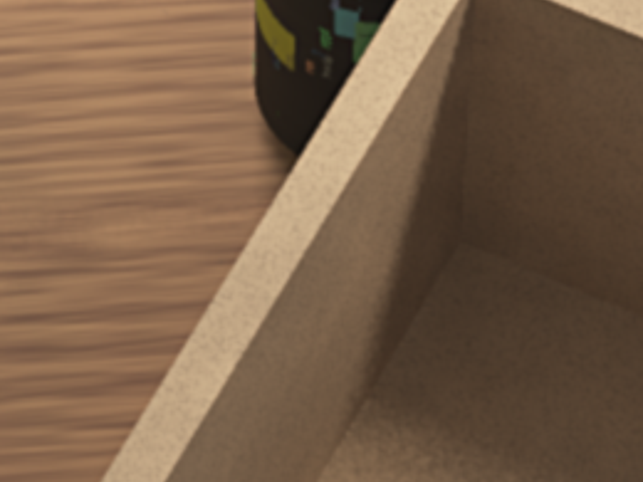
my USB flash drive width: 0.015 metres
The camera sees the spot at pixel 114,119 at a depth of 2.11 metres.
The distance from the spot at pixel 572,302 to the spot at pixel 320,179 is 0.14 metres.
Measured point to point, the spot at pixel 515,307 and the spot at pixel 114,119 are 0.12 metres apart.
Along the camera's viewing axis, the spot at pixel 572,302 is 2.07 metres out.
